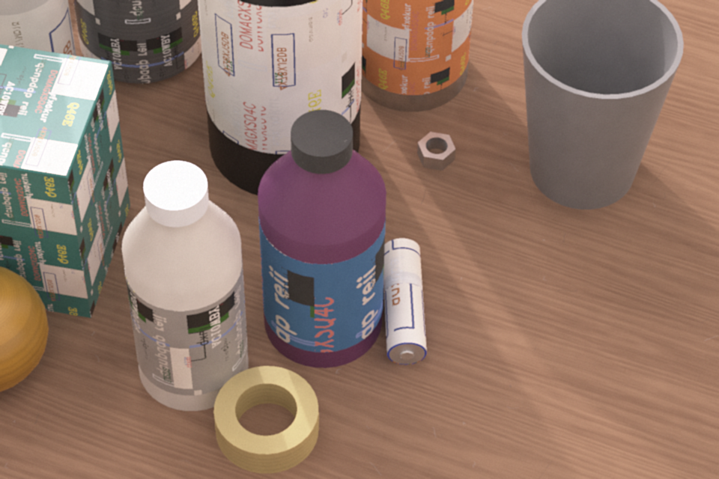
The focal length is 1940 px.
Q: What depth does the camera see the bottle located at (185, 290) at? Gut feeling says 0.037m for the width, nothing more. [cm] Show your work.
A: Actual size ≈ 5.7 cm
Edges: (127, 290), (243, 281)
Size in the image = √((243 − 127)² + (290 − 281)²) = 116 px
Depth = focal length × actual size ÷ size in the image = 1940 × 5.7 ÷ 116 = 95.3 cm
